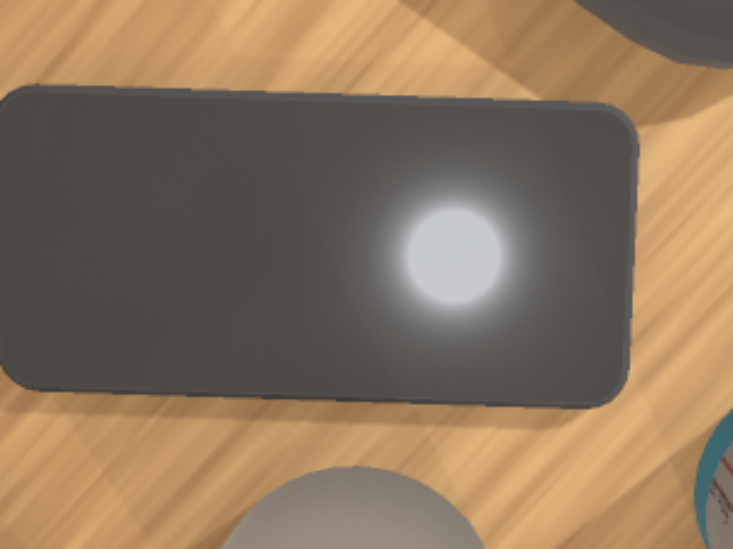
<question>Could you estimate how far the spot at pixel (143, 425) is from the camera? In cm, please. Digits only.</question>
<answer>26.1</answer>
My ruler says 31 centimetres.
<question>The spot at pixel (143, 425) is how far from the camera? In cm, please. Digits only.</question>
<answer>31</answer>
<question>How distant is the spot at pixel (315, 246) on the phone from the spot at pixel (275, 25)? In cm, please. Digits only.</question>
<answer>6.4</answer>
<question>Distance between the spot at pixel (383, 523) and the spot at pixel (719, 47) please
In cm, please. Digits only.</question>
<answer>15.3</answer>
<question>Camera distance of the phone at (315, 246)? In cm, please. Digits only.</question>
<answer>28.6</answer>
